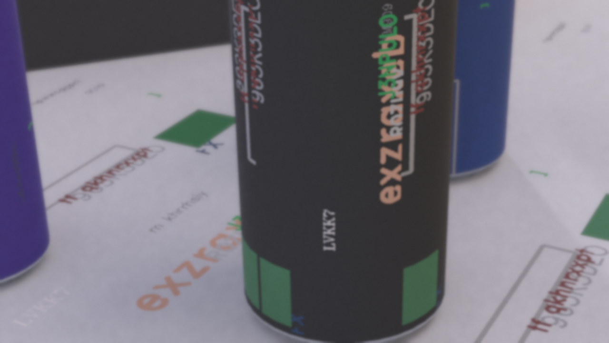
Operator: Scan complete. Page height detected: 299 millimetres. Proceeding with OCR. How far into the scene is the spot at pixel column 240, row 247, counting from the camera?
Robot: About 386 millimetres.
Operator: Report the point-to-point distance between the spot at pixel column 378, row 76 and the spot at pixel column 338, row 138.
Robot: I get 21 millimetres.
